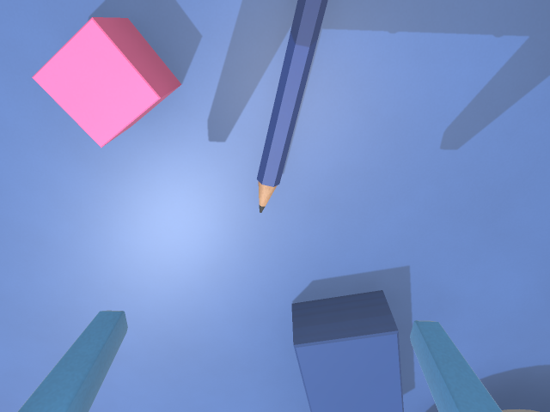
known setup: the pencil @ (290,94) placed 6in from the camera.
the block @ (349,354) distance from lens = 8in
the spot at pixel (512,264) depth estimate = 8in
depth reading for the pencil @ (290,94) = 6in
